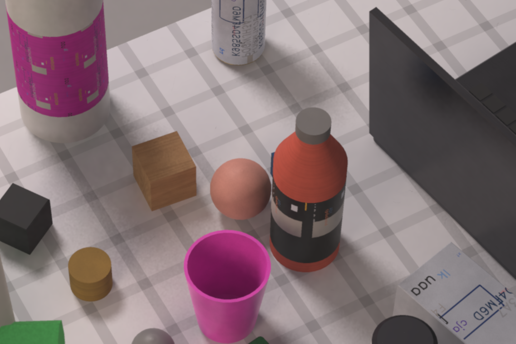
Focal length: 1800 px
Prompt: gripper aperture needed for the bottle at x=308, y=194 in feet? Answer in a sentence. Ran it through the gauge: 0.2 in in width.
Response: It looks closer to 0.2 feet, so I'd double-check that 0.2 in.

